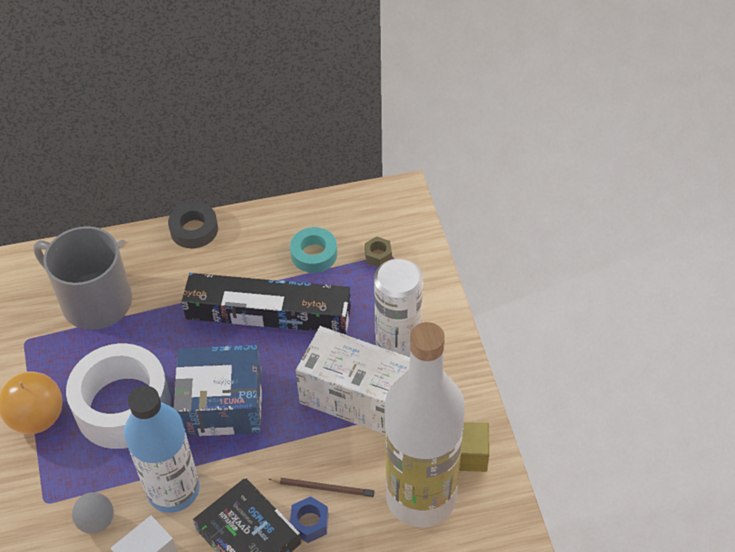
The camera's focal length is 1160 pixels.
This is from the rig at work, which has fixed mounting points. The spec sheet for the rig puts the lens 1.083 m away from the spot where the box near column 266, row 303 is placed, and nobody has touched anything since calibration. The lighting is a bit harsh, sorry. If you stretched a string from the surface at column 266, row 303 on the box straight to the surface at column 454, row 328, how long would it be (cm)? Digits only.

17.9

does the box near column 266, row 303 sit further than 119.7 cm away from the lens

Nope

